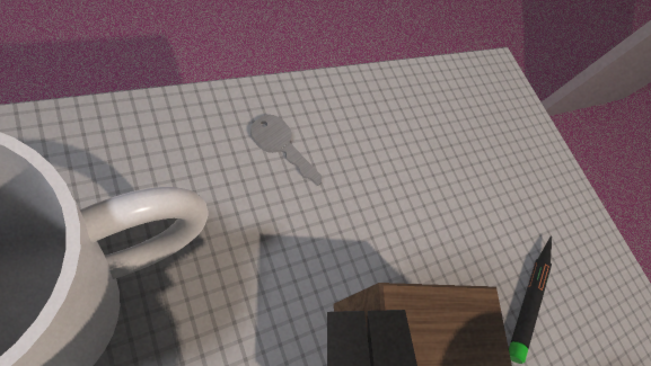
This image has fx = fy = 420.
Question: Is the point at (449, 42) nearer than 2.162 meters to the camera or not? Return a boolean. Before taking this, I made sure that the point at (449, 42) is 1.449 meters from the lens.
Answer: True.

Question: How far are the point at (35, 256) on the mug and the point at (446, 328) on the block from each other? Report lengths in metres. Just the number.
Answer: 0.169

